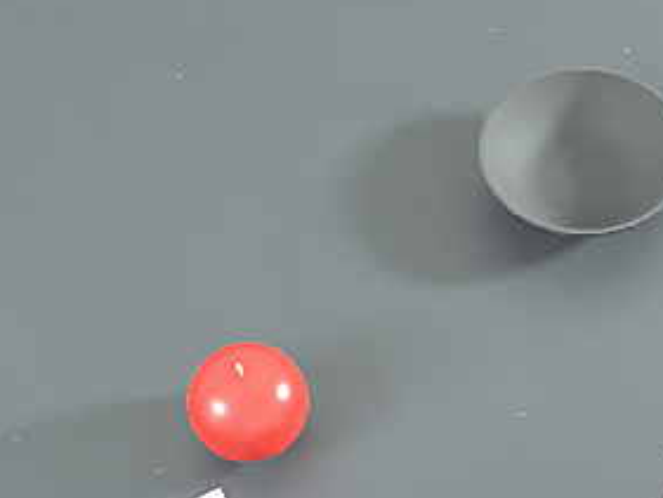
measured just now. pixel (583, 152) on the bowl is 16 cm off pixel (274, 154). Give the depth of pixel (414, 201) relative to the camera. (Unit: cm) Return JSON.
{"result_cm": 91.8}
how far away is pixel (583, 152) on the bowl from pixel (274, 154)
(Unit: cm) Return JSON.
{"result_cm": 16}
